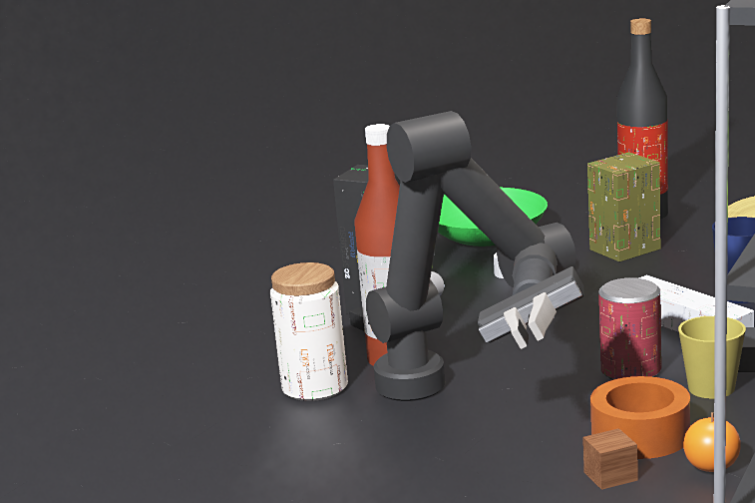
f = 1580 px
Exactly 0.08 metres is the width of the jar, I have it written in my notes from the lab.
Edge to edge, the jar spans 0.08 metres.
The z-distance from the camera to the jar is 1.88 metres.
